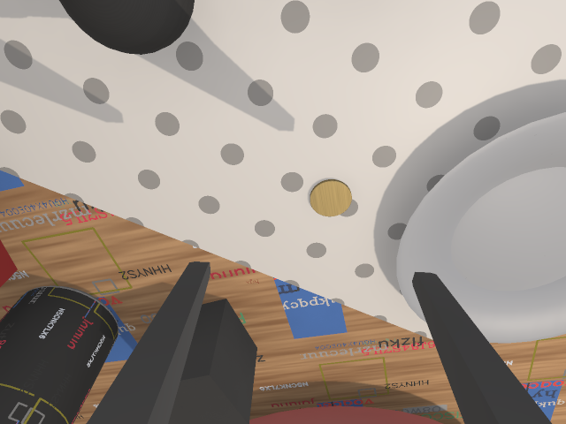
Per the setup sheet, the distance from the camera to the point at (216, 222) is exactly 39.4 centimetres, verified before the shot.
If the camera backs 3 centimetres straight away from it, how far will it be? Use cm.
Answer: 42.4 centimetres.
